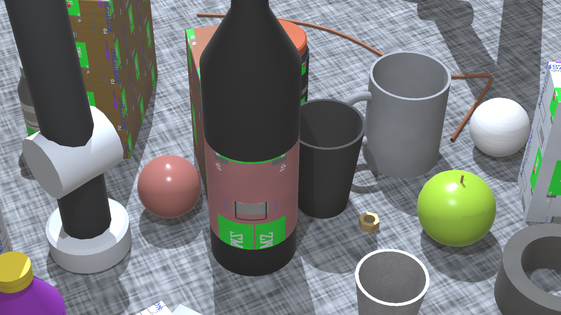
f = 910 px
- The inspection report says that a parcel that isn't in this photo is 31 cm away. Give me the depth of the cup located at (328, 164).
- 89.5 cm
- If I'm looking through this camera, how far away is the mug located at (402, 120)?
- 95.2 cm
